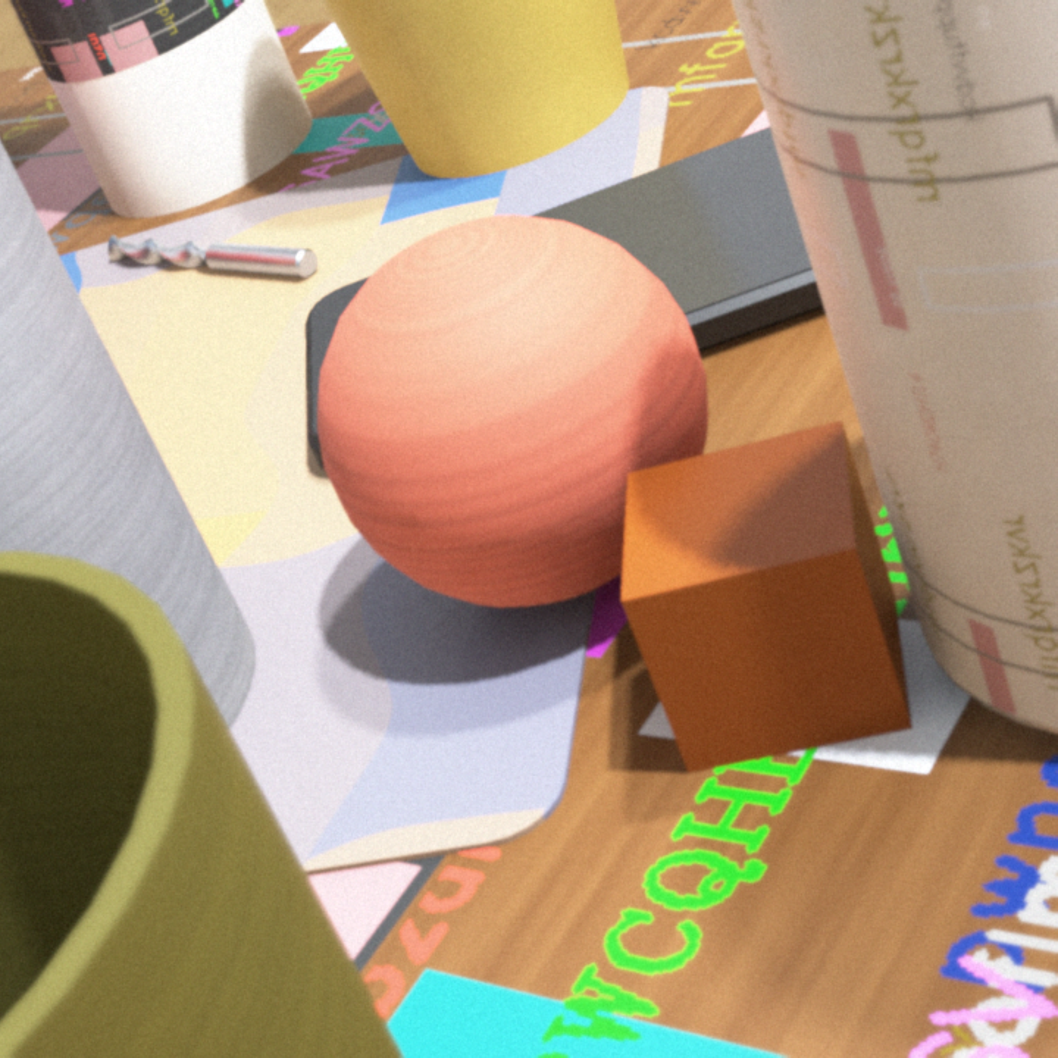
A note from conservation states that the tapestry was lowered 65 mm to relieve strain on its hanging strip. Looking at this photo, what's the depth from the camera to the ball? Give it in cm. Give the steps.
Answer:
True size ≈ 4.9 cm
Edge pixels: (352, 301), (626, 487)
Size in pixels = √((626 - 352)² + (487 - 301)²) = 331 px
Focal length ≈ 2040 px
Depth = focal length · true size / size in pixels = 2040 · 4.9 / 331 = 30.2 cm
